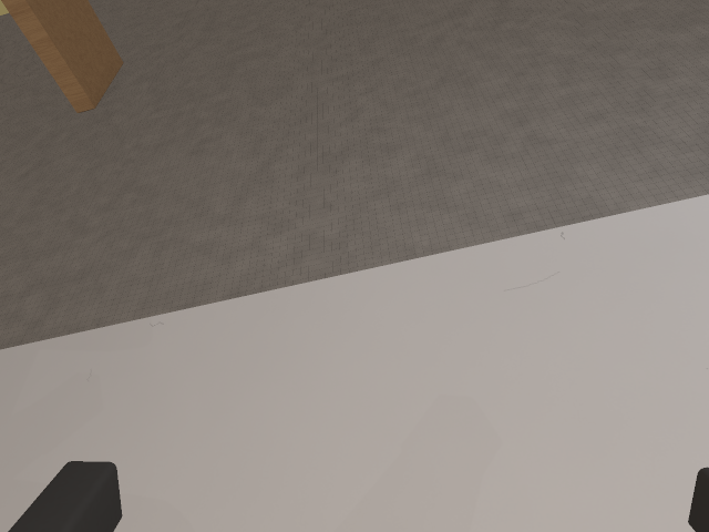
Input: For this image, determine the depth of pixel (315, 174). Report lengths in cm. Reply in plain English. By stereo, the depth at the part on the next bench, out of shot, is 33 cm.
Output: Approximately 146 centimeters.
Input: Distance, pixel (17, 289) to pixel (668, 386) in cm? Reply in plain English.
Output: Estimated: 161.5 centimeters.
